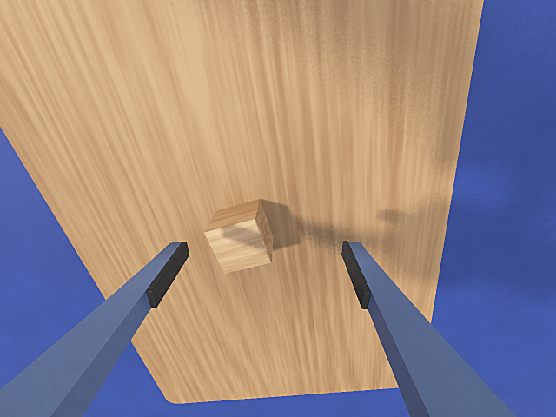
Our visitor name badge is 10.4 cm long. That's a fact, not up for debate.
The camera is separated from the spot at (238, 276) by 19.1 cm.
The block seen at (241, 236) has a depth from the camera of 13.8 cm.
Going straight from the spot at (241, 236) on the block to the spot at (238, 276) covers 6.7 cm.
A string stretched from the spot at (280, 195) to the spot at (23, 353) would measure 31.2 cm.
